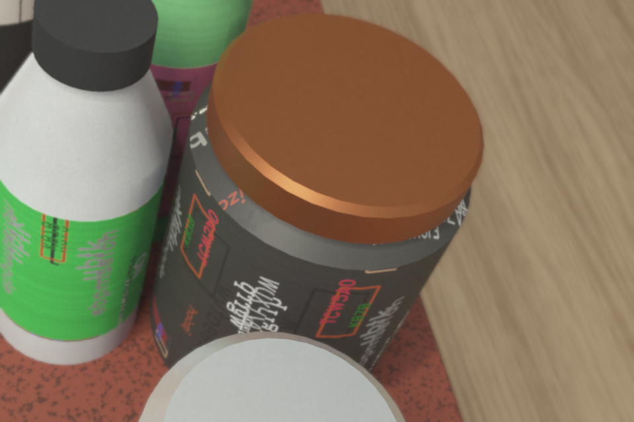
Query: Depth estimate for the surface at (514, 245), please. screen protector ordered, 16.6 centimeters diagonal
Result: 132.3 centimeters
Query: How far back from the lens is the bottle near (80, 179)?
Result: 24.5 centimeters
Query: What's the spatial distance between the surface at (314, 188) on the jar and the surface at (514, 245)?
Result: 112.5 centimeters
